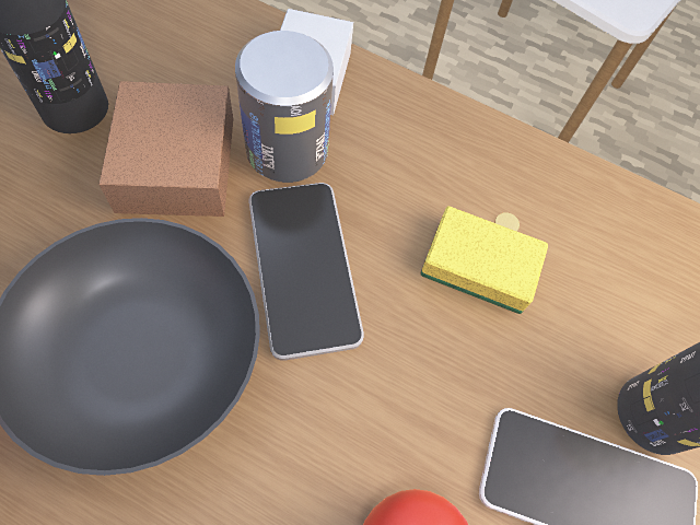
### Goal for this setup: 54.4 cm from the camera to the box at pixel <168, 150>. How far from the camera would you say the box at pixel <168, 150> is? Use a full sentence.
In camera coordinates, the box at pixel <168, 150> has a depth of 49.2 cm.

